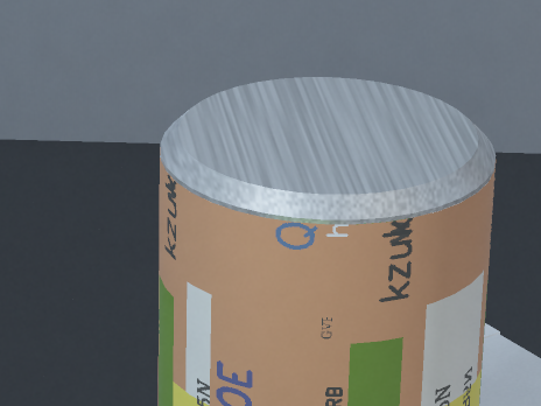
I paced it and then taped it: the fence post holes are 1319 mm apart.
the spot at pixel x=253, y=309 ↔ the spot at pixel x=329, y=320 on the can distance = 16 mm
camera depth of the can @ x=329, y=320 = 569 mm
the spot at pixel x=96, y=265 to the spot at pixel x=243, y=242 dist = 3013 mm
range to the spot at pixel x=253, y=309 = 571 mm
